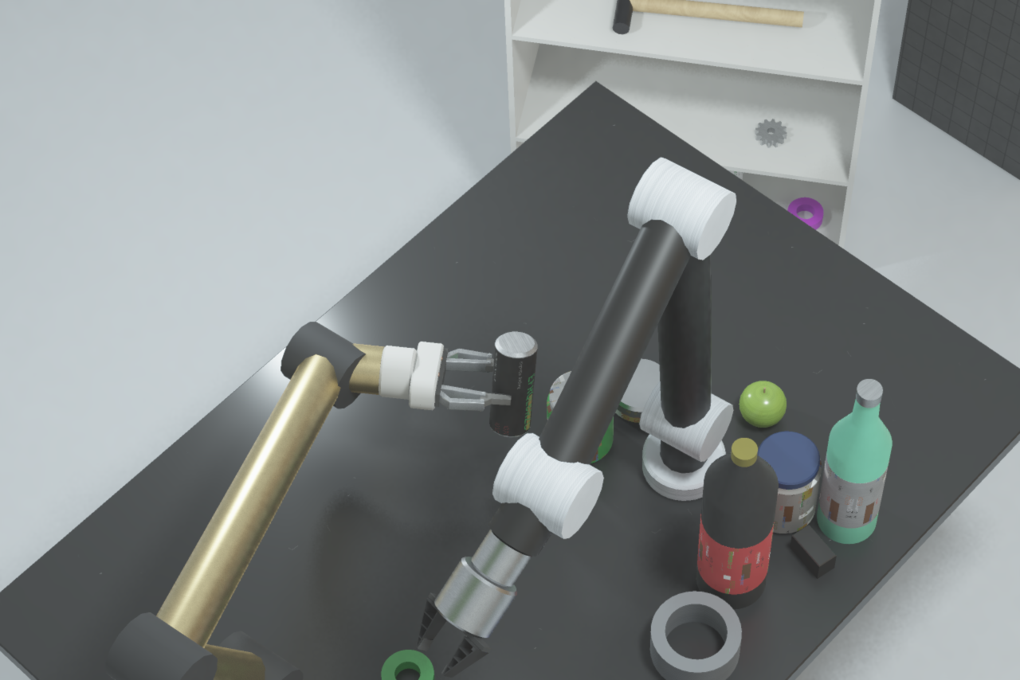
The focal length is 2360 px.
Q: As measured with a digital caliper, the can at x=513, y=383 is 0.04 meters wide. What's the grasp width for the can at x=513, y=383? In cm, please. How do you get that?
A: True size = 4.0 cm (your figure)
No estimate is needed, so the answer is 4.0 cm.
